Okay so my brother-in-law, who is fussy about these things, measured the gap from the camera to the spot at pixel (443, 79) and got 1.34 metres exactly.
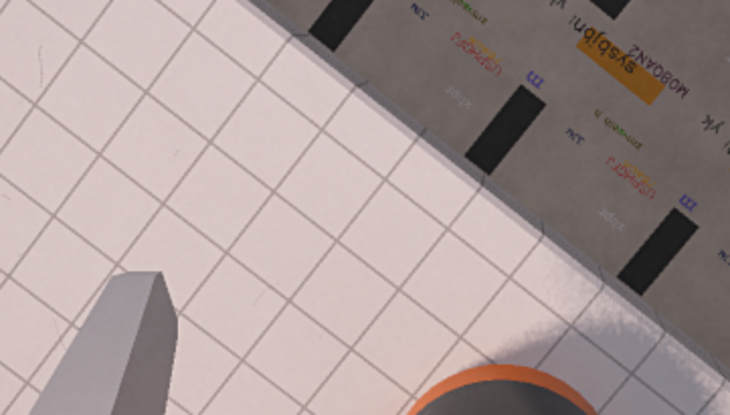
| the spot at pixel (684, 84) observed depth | 1.3 metres |
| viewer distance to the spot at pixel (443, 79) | 1.34 metres |
